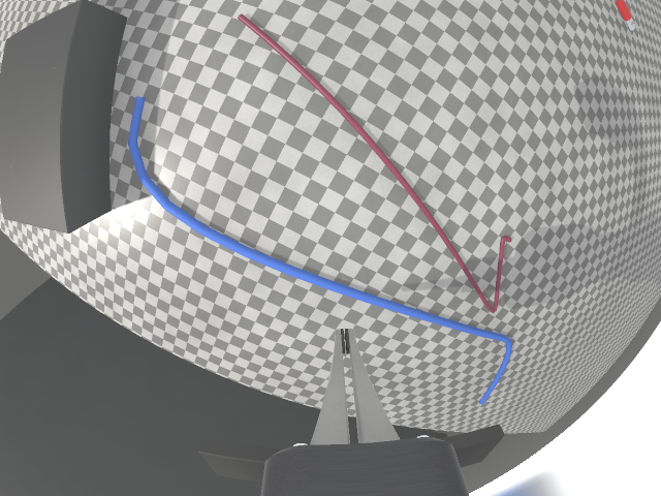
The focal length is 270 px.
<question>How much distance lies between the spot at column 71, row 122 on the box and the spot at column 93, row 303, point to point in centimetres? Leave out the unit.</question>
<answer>16.6</answer>
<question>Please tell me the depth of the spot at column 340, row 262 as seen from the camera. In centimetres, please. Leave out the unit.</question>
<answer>17.2</answer>
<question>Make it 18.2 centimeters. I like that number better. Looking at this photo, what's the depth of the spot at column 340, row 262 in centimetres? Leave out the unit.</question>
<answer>17.2</answer>
